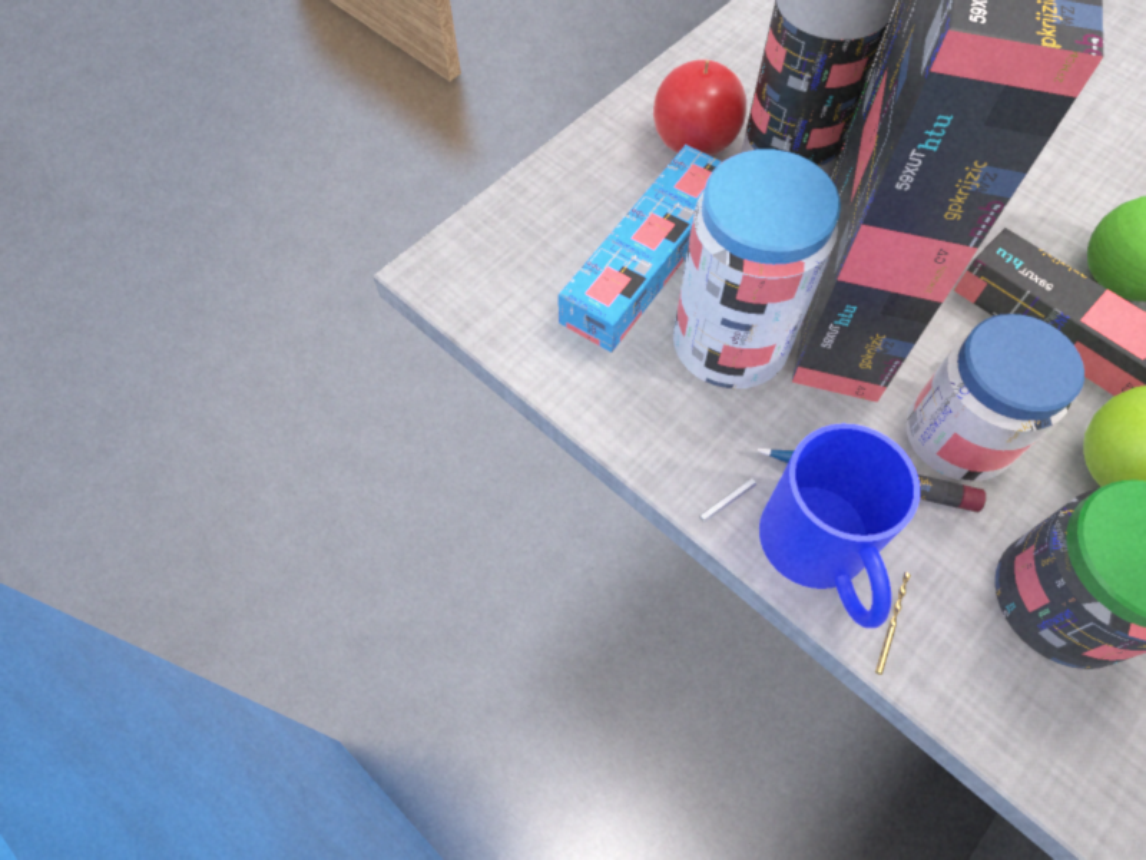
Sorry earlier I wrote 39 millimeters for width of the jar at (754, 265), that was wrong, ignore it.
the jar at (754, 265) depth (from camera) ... 453 millimeters
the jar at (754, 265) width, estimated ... 79 millimeters
